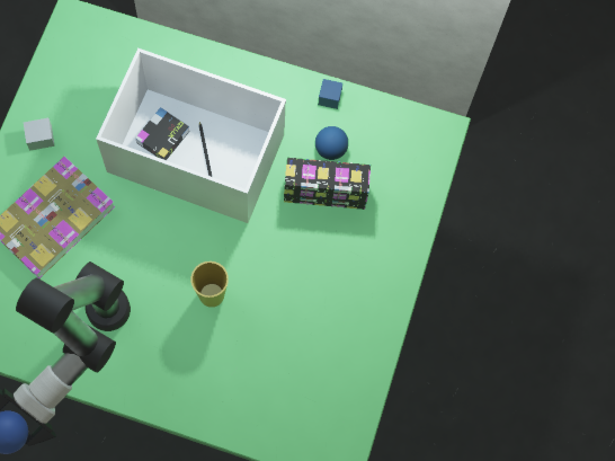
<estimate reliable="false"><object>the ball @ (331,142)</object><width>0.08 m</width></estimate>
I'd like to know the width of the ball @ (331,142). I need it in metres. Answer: 0.06 m.
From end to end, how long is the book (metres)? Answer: 0.2 m.
